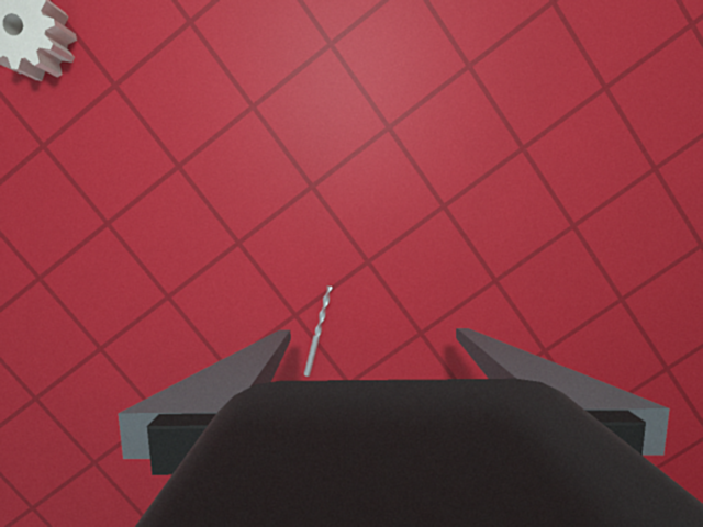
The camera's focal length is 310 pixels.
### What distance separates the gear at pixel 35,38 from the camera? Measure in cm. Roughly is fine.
The camera depth at the gear at pixel 35,38 is 16 centimetres.

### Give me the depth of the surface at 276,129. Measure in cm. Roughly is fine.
Along the camera's viewing axis, the surface at 276,129 is 18 centimetres out.

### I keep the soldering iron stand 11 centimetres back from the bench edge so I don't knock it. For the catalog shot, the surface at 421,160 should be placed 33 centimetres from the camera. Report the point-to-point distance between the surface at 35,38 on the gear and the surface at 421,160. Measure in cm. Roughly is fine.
Going straight from the surface at 35,38 on the gear to the surface at 421,160 covers 21 centimetres.

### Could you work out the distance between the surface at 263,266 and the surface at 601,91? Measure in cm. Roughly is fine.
From the surface at 263,266 to the surface at 601,91 it is 22 centimetres.

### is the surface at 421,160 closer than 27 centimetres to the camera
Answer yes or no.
Yes

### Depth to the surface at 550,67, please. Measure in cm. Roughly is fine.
The camera depth at the surface at 550,67 is 17 centimetres.

